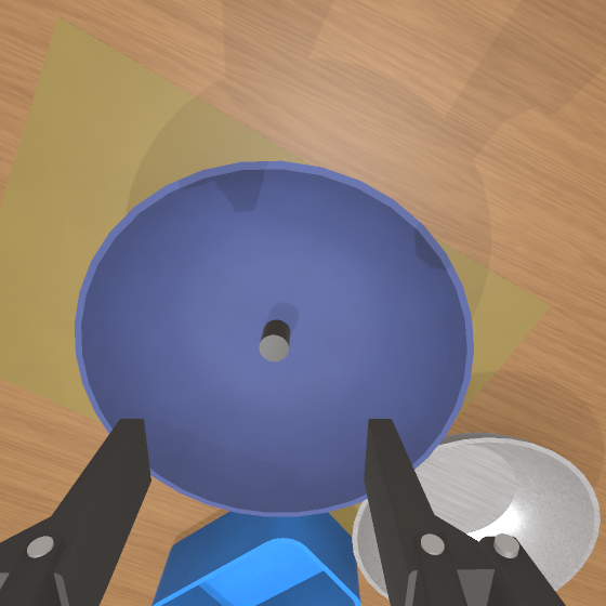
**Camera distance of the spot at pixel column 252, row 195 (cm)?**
around 20.4 centimeters

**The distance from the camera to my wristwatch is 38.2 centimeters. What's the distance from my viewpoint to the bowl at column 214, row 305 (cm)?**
around 25 centimeters

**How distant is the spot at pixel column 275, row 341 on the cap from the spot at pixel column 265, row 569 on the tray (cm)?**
around 19.6 centimeters

